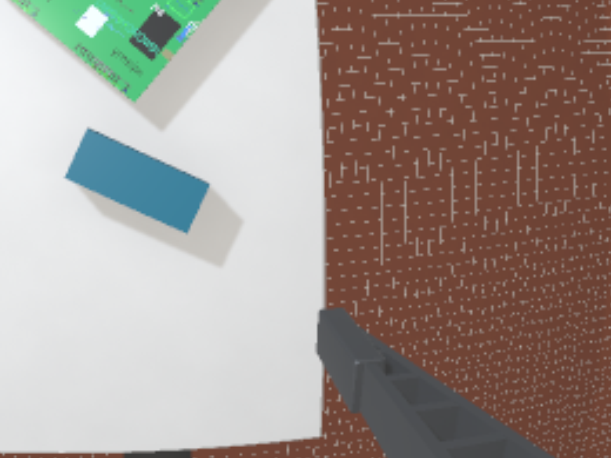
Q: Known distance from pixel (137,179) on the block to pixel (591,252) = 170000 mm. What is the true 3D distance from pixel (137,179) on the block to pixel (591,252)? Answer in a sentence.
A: I think there's been a mix-up: it looks like 1361 mm, not 170000 mm.
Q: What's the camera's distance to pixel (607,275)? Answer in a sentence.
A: I'd say 1562 mm.
